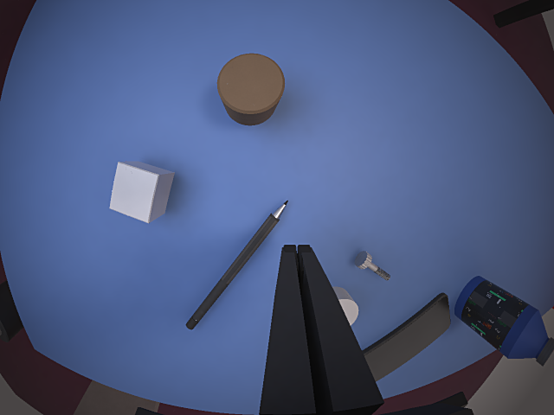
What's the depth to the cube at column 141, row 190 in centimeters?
Approximately 12.2 centimetres

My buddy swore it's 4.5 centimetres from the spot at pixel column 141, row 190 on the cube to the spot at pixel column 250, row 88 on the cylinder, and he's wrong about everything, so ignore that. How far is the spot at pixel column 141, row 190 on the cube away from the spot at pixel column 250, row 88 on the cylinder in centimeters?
Approximately 8.7 centimetres

